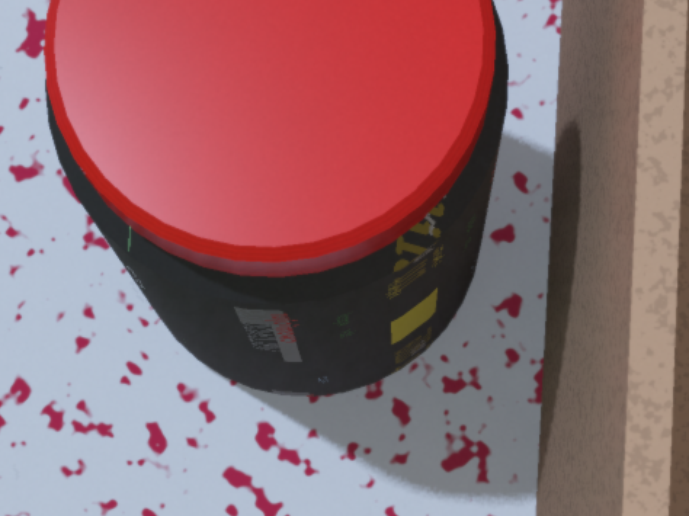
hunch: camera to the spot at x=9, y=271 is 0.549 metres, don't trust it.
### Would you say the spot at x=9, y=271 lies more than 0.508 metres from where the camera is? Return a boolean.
false

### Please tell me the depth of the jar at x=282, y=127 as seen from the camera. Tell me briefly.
Roughly 0.293 metres.

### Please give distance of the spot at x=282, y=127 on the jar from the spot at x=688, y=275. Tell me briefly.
~0.153 metres

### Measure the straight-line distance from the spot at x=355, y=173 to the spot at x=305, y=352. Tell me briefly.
That's roughly 0.071 metres.

